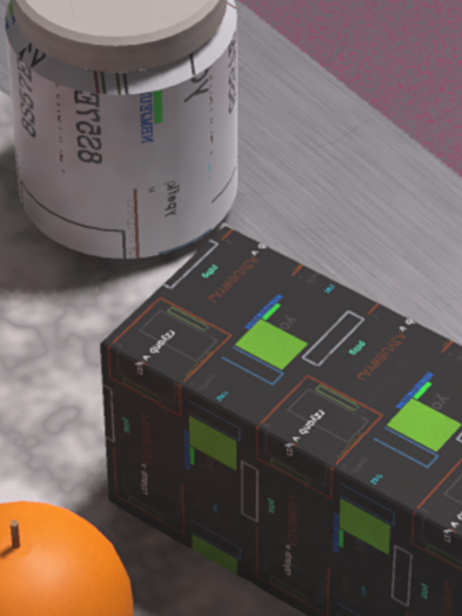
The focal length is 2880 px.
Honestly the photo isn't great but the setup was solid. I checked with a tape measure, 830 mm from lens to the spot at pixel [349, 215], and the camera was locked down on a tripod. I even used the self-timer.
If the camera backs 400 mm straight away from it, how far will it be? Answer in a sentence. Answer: It works out to 1230 mm.
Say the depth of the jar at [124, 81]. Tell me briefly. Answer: Depth: 765 mm.
